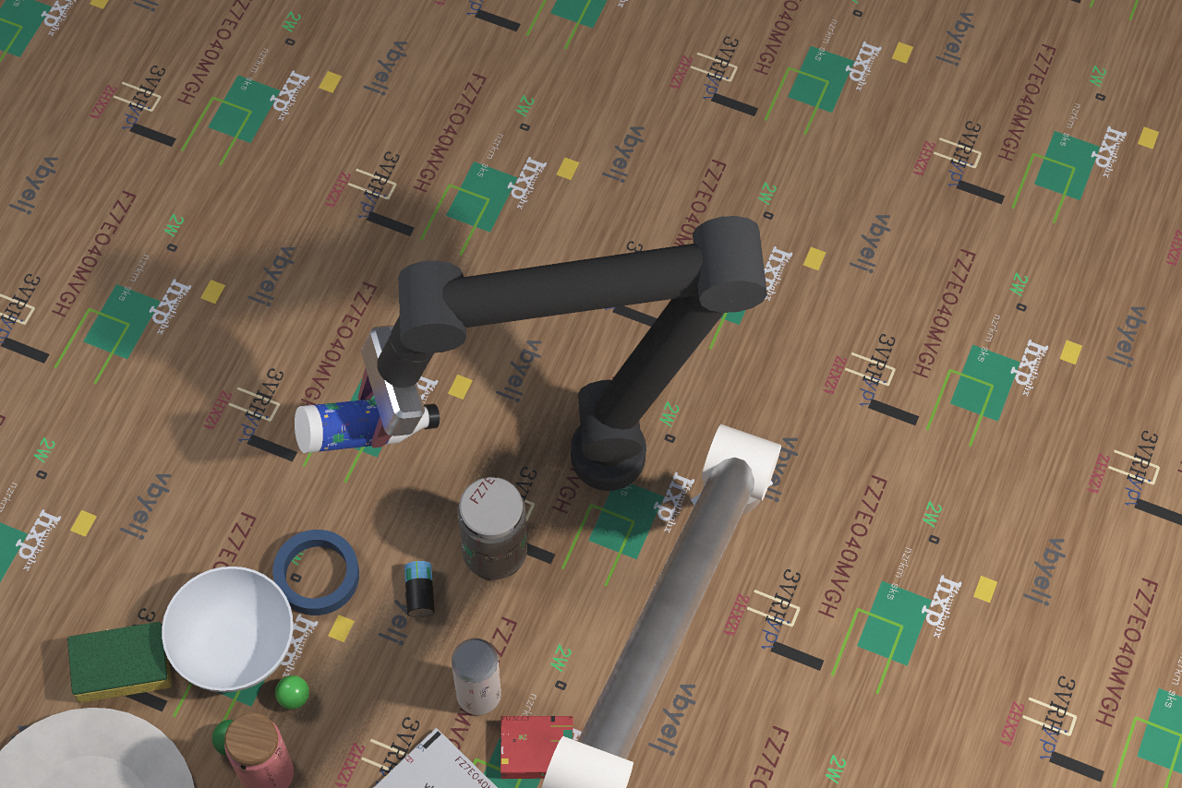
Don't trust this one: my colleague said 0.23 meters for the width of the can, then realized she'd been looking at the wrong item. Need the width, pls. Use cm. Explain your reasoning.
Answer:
Distance ≈ 246.2 cm
Opposite edges: (454, 678), (499, 674)
Size in the image = √((499 - 454)² + (678 - 674)²) = 45 px
Focal length ≈ 2170 px
True size = distance · size in the image / focal length = 246.2 · 45 / 2170 = 5.1 cm
